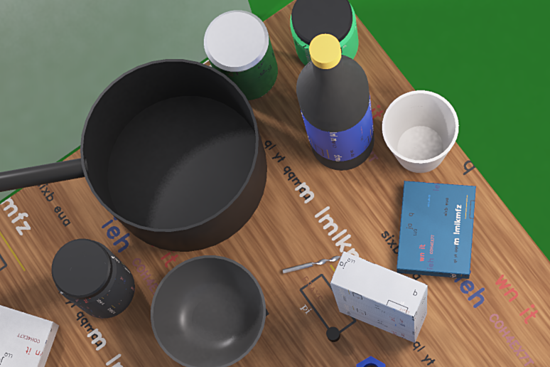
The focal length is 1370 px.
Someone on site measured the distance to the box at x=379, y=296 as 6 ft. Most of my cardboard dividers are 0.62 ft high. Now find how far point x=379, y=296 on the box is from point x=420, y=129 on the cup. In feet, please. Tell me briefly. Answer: 1.2 ft
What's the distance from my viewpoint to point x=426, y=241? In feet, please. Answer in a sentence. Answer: The depth is 6.7 ft.
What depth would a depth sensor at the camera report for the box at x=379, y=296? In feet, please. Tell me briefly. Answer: Depth: 6 ft.
